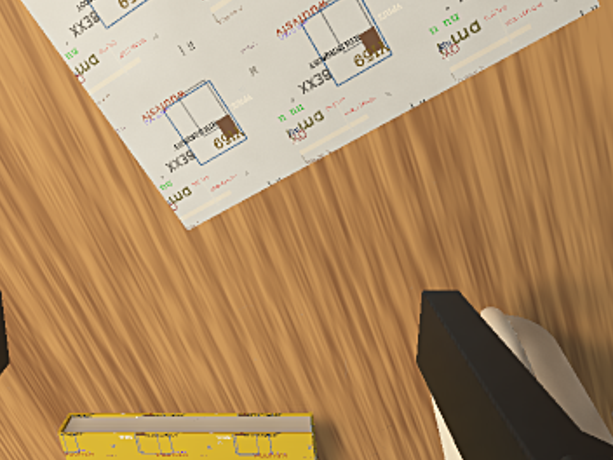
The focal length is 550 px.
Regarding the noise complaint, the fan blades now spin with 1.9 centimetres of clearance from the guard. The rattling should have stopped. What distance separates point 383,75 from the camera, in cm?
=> About 23.9 centimeters.
